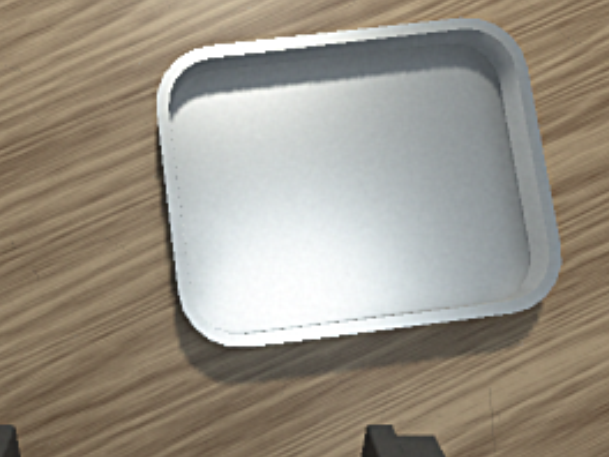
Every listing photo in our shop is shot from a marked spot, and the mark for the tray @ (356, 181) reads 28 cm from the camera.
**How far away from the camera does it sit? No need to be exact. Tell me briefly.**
The distance between the lens and the tray @ (356, 181) is 28 cm.

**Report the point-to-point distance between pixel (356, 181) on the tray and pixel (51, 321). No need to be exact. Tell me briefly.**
The vector from pixel (356, 181) on the tray to pixel (51, 321) has a length of 16 cm.

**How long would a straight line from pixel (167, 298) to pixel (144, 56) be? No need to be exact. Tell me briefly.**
Between pixel (167, 298) and pixel (144, 56), the distance is 12 cm.

